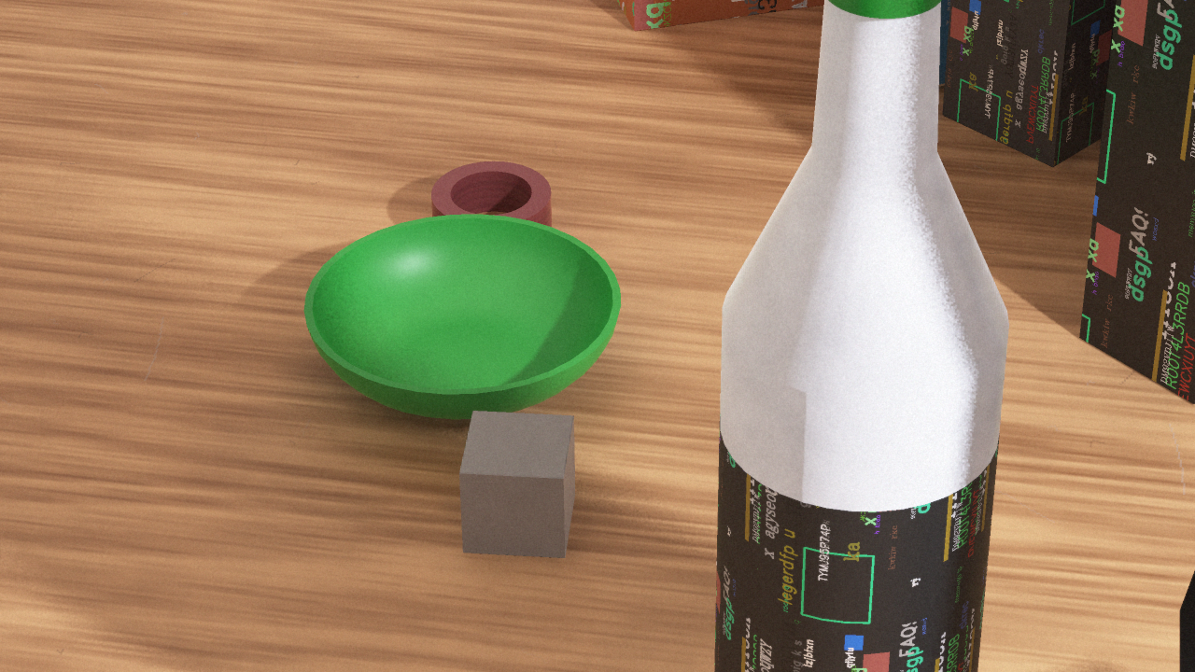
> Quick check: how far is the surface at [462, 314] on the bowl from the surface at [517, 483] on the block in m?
0.143 meters
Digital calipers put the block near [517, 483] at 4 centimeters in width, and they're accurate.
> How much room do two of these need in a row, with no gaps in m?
That would be 0.08 meters.
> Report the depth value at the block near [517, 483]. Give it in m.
It's 0.96 meters away.
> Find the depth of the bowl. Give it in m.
The depth is 1.091 meters.
